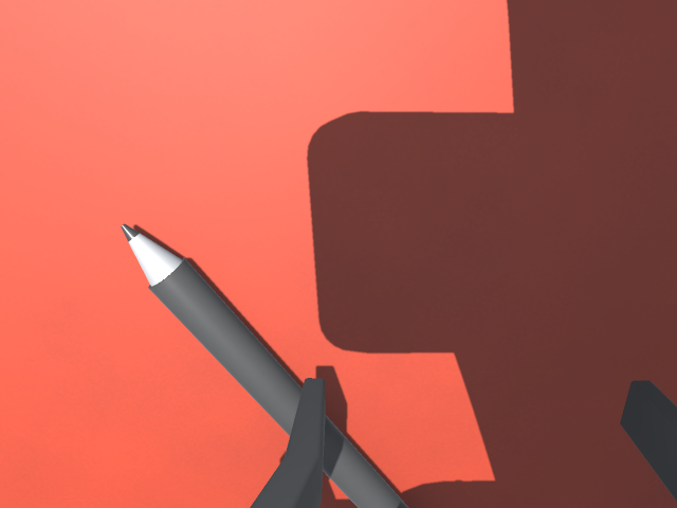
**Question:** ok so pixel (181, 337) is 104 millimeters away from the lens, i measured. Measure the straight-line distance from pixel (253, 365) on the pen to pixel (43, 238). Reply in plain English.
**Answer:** The straight-line distance between pixel (253, 365) on the pen and pixel (43, 238) is 46 millimeters.

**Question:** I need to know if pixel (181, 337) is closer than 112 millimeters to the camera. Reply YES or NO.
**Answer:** YES

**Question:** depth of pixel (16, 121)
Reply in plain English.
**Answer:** The depth at pixel (16, 121) is 87 millimeters.

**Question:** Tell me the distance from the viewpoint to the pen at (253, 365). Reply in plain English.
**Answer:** Along the camera's viewing axis, the pen at (253, 365) is 98 millimeters out.

